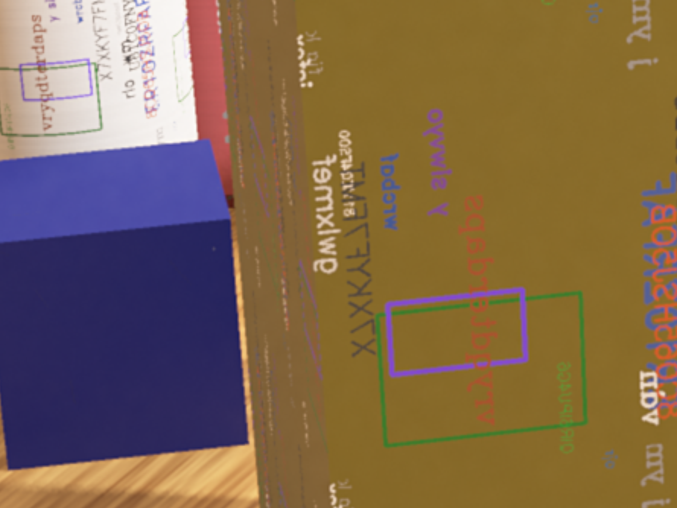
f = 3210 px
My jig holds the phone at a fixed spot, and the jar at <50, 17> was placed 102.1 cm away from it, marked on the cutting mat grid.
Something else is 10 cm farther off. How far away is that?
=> It works out to 112.1 cm.
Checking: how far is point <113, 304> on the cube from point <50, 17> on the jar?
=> Straight line: 12.2 cm.
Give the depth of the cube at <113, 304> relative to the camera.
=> The depth is 94.4 cm.
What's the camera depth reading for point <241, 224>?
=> Depth: 84.5 cm.
